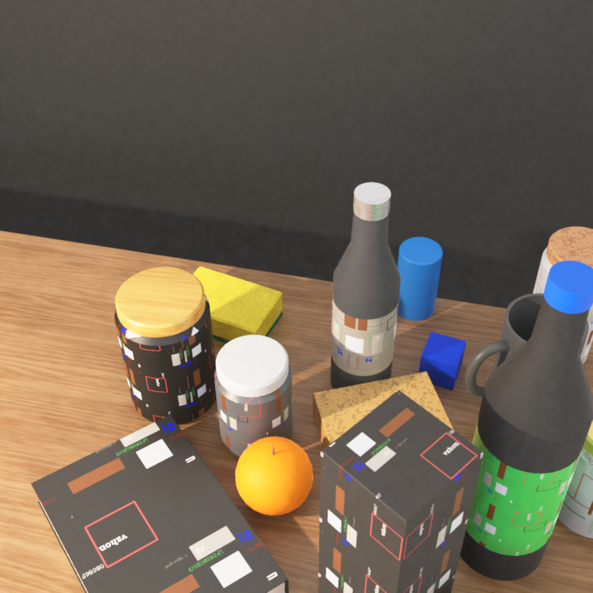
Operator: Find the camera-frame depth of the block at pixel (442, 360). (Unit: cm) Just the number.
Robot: 83.5
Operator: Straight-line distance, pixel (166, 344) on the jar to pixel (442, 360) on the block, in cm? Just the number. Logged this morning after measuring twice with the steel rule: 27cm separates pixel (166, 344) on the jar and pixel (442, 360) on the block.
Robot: 27
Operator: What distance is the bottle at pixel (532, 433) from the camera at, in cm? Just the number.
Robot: 58
